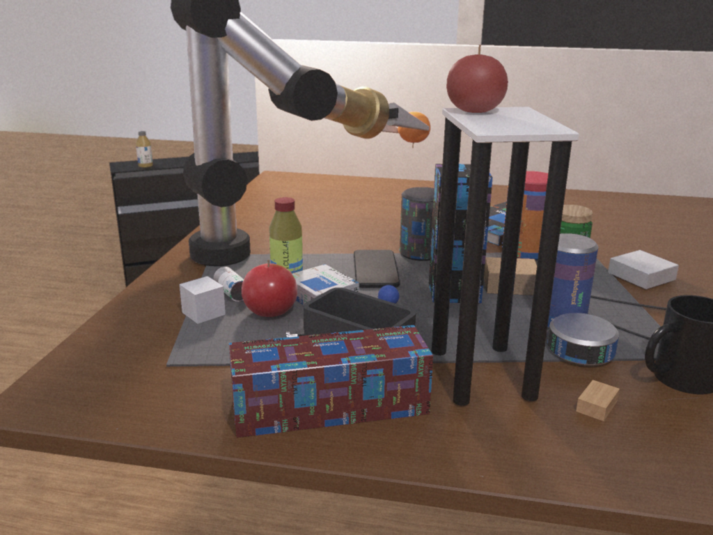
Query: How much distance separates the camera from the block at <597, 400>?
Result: About 775 mm from the camera.
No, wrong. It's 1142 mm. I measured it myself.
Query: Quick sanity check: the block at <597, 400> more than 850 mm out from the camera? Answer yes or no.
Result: yes
